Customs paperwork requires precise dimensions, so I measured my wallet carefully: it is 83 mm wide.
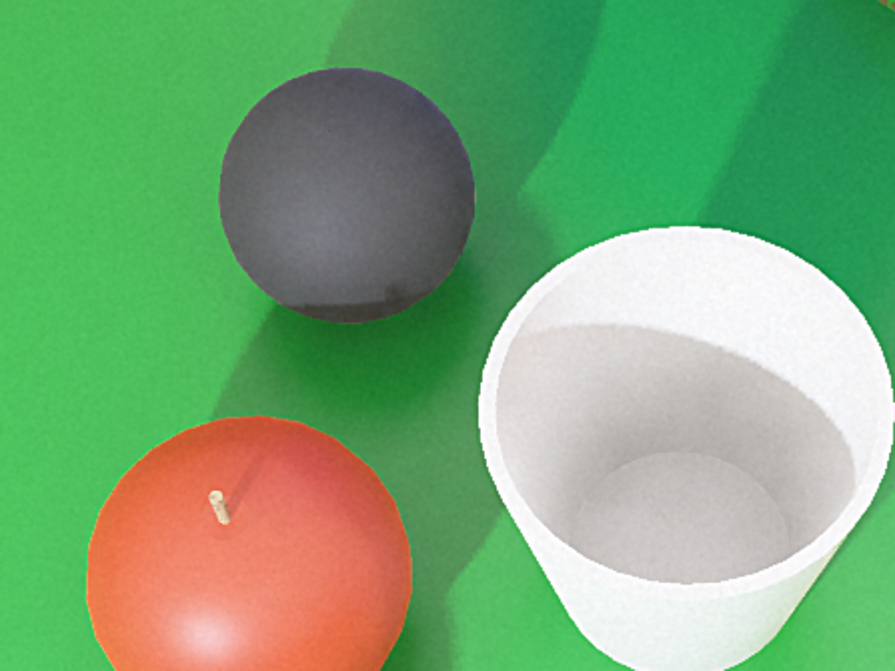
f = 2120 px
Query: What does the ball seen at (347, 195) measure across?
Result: 55 mm
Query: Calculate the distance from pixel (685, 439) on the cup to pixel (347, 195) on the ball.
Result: 91 mm
